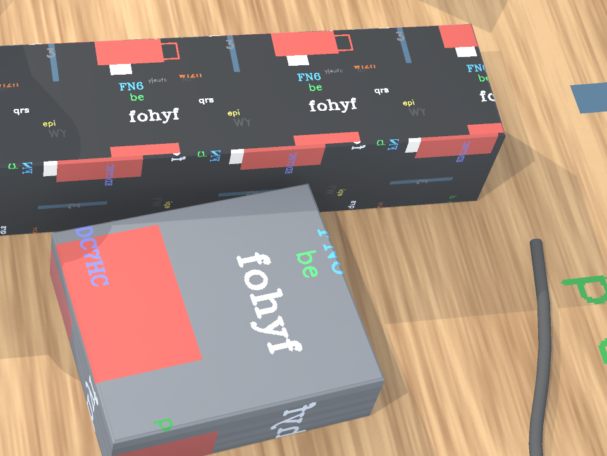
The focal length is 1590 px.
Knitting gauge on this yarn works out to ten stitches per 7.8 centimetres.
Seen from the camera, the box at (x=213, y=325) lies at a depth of 45.6 centimetres.
